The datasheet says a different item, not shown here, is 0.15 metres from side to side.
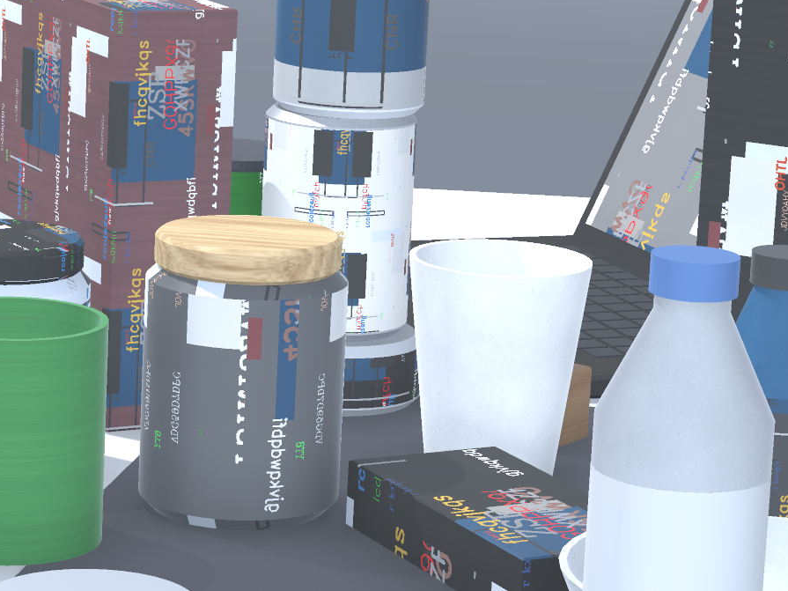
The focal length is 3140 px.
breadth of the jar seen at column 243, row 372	0.09 metres
